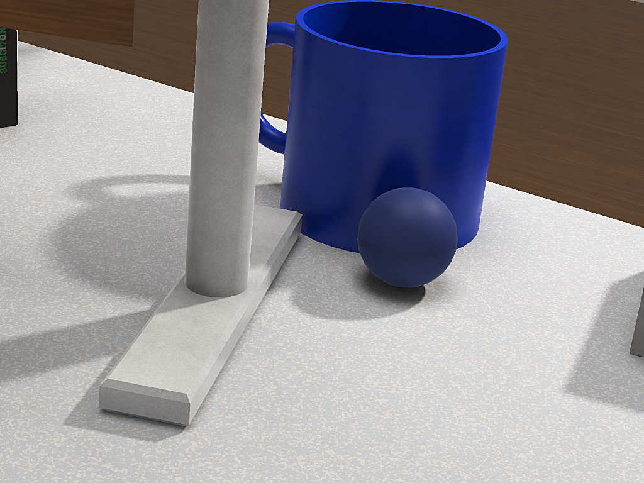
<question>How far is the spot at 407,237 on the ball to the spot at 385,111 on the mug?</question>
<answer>Roughly 2.2 inches.</answer>
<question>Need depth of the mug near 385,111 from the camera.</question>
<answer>Roughly 19.8 inches.</answer>
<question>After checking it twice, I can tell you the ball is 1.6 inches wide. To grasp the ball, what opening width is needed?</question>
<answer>1.6 inches.</answer>
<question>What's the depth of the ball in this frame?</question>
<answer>Roughly 19.8 inches.</answer>
